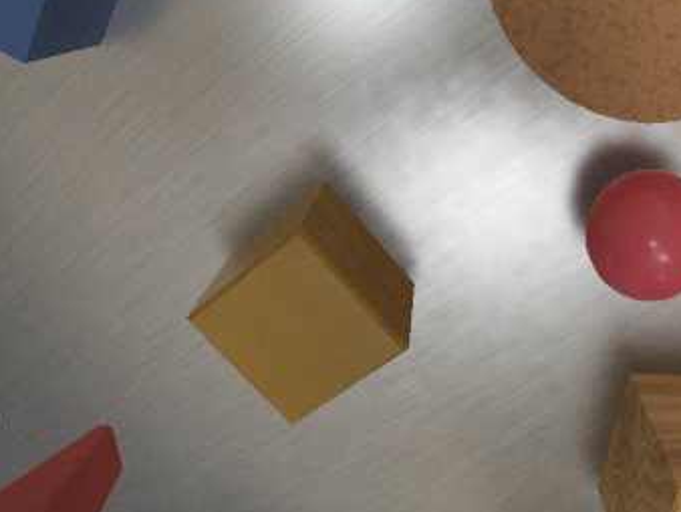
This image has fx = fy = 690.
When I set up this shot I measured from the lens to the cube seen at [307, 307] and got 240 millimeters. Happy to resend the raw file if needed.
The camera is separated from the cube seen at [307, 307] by 240 millimeters.
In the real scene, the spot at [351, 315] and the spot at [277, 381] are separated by 41 millimeters, point to point.
